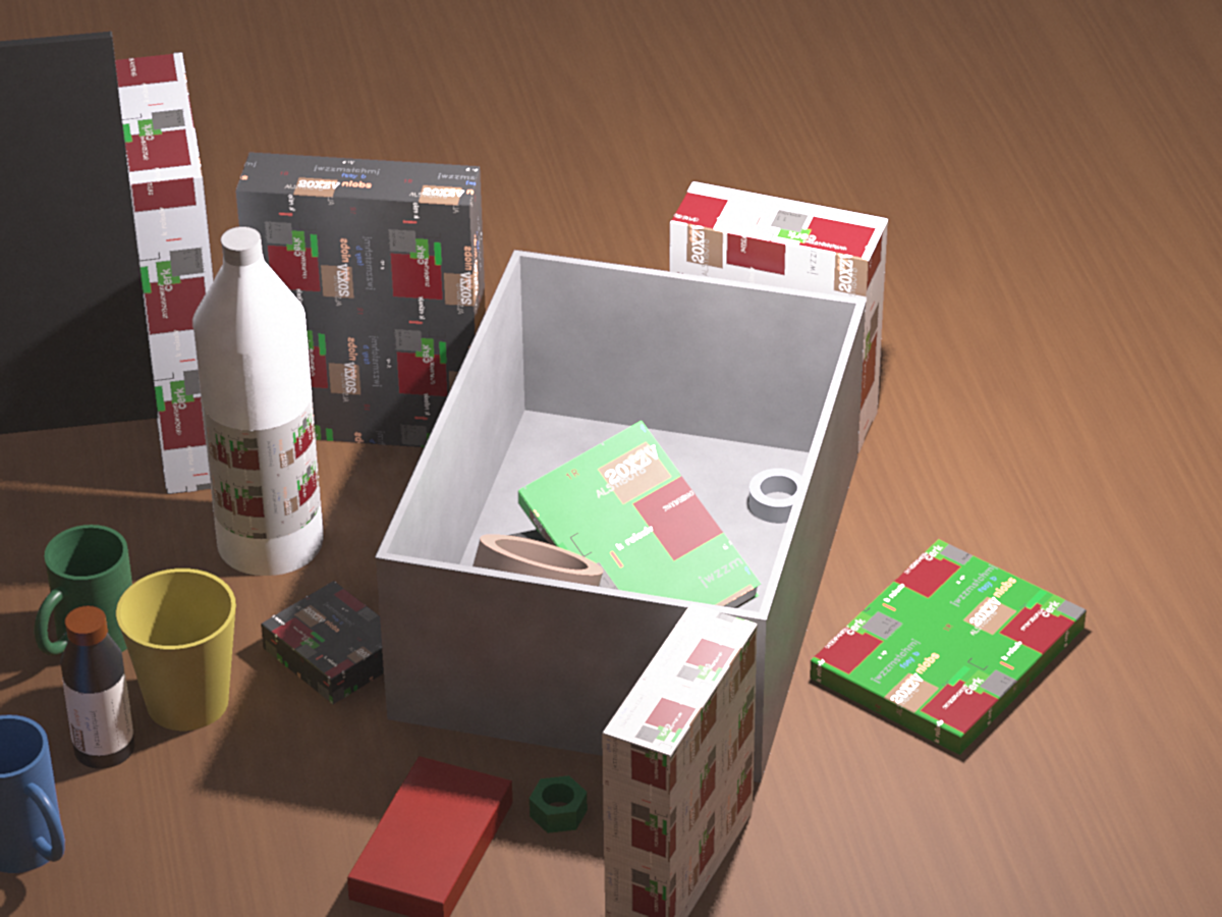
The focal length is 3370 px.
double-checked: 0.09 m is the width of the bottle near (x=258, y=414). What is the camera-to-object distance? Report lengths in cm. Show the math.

Actual size = 9.0 cm (given)
Opposite edges: (201, 407), (311, 395)
Size in the image = sqrt((311 - 201)^2 + (407 - 395)^2) = 111 px
Depth = focal length * actual size / size in the image = 3370 * 9.0 / 111 = 273.2 cm
